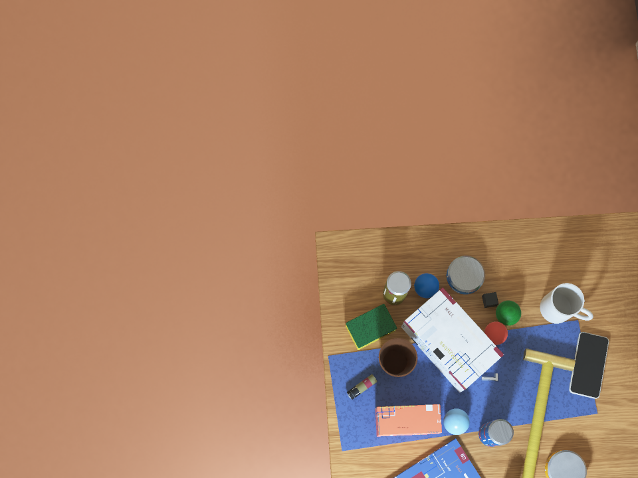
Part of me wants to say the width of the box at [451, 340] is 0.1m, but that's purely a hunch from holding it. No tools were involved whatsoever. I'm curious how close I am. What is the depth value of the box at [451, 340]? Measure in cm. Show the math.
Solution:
Physical size ≈ 12.4 cm
Edges: (430, 359), (473, 321)
Size in the image = √((473 − 430)² + (359 − 321)²) = 57 px
Focal length ≈ 970 px
Depth = focal length × physical size / size in the image = 970 × 12.4 / 57 = 211.0 cm
